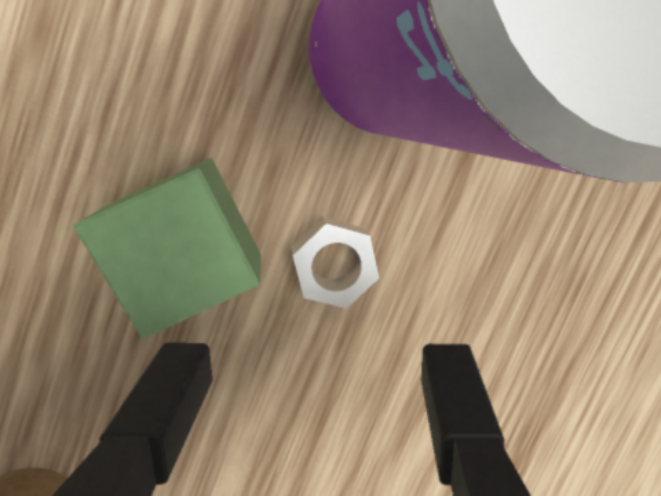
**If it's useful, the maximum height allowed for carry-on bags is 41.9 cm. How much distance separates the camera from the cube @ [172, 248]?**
14.8 cm or so.

